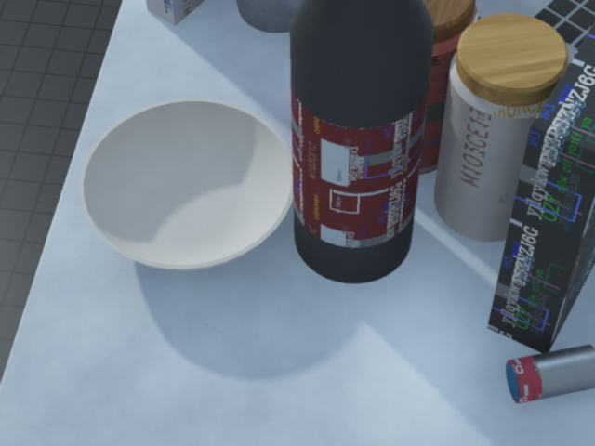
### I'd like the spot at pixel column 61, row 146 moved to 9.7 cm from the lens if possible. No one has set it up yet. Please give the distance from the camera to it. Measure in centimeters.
202.6 cm

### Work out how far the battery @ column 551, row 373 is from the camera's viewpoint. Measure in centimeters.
72.1 cm

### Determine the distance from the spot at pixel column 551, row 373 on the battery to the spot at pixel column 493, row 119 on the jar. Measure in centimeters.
15 cm

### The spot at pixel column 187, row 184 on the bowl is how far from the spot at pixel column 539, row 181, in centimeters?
27.4 cm

